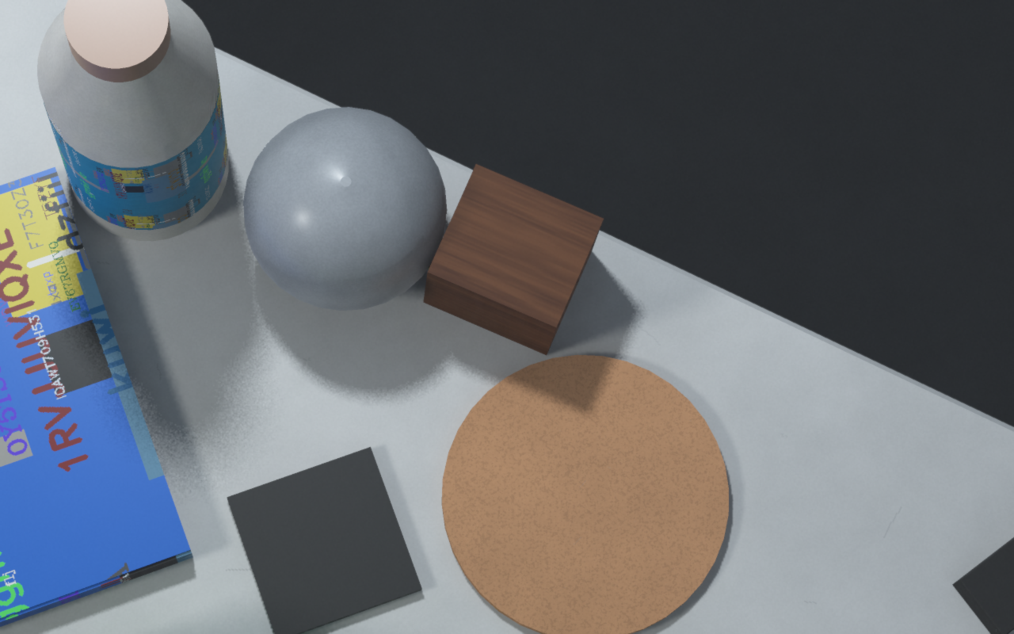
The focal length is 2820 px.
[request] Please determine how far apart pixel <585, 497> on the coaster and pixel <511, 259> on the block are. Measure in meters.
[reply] 0.085 m
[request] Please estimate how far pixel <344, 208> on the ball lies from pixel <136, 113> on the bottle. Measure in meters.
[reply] 0.084 m
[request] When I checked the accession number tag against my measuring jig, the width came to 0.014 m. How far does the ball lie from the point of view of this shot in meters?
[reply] 0.89 m
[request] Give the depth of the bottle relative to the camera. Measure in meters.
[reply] 0.837 m
